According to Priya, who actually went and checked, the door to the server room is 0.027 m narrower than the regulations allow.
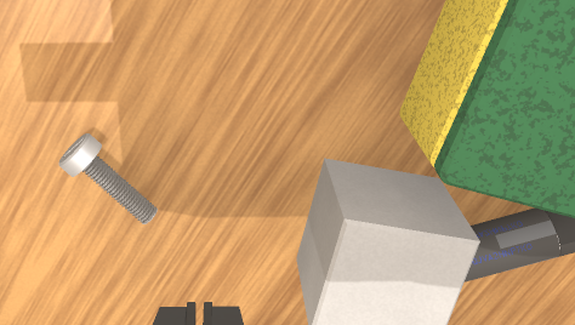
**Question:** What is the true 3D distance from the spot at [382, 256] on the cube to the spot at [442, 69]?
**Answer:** around 0.046 m

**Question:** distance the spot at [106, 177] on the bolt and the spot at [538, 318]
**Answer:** around 0.139 m

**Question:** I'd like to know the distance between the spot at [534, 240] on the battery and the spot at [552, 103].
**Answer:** around 0.057 m

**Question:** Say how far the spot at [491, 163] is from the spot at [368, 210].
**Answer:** around 0.031 m

